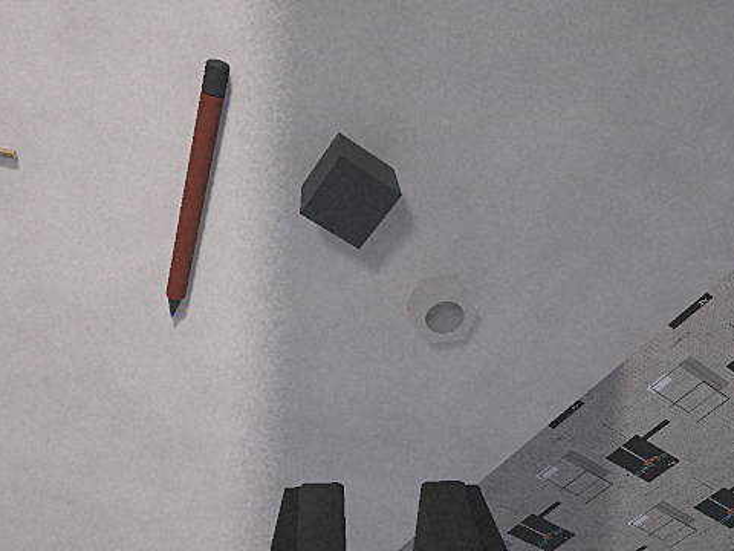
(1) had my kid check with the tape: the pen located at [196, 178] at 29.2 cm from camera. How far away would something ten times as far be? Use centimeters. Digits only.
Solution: 292
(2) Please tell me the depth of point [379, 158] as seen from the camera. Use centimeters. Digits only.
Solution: 30.6
